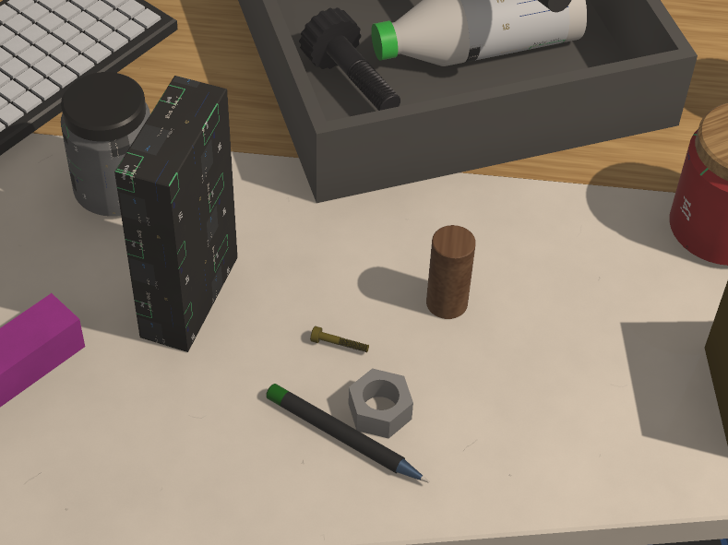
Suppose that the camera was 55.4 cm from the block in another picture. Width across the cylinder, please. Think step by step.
Distance ~ 100.6 cm
Edge pixels: (429, 269), (471, 274)
Apparent size = sqrt((471 - 429)**2 + (274 - 269)**2) = 42 px
Focal length ~ 1460 px
True size = distance * apparent size / focal length = 100.6 * 42 / 1460 = 2.9 cm
